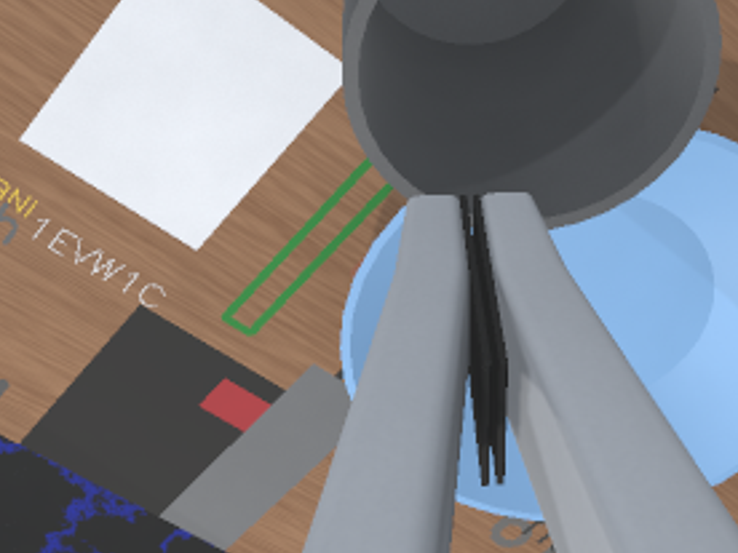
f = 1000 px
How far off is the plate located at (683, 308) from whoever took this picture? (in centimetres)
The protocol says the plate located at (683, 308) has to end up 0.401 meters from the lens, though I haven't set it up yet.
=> 33.4 cm
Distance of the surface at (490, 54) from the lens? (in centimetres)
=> 27.1 cm
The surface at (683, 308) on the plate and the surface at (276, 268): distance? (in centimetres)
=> 13.5 cm
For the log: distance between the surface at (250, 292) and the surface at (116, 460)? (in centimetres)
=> 9.2 cm
